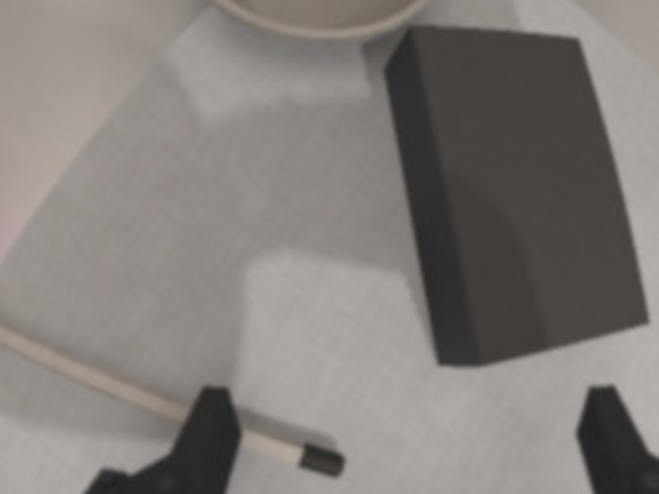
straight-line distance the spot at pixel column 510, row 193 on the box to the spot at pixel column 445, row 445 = 3.4 inches
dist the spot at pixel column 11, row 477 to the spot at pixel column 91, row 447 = 1.2 inches
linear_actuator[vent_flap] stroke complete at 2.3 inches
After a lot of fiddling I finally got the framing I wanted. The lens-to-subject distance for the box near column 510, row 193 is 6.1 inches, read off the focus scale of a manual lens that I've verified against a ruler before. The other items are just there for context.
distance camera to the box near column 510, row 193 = 6.1 inches
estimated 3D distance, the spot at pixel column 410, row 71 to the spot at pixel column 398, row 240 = 2.2 inches
